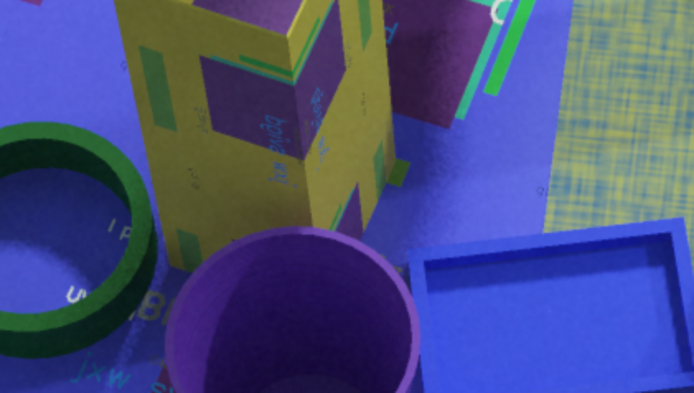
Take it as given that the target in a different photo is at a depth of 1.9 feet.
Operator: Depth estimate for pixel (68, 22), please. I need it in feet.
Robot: 4.7 feet
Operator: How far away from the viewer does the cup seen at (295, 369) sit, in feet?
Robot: 4.4 feet
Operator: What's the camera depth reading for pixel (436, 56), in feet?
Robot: 4.7 feet
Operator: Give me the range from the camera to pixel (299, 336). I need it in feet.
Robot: 4.4 feet
